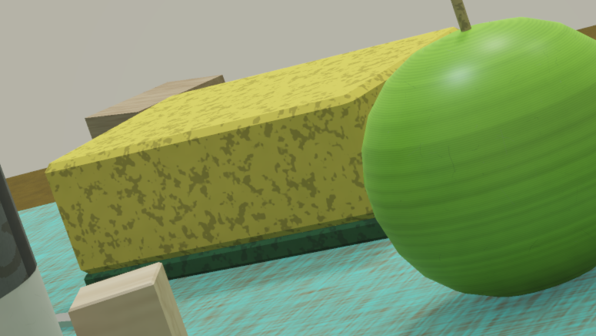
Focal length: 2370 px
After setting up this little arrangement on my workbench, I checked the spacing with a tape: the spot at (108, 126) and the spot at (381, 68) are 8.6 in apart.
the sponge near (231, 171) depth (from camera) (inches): 34.6
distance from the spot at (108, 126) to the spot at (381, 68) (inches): 8.6
